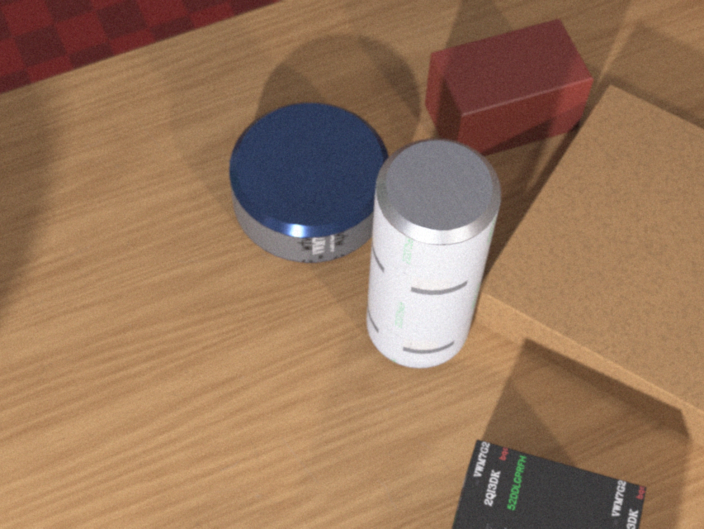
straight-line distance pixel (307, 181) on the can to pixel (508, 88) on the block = 11.9cm
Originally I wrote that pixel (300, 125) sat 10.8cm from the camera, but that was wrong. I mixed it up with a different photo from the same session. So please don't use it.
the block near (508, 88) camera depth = 63.4cm
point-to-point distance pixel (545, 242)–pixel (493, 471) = 13.5cm
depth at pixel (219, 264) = 63.5cm
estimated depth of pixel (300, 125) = 63.6cm
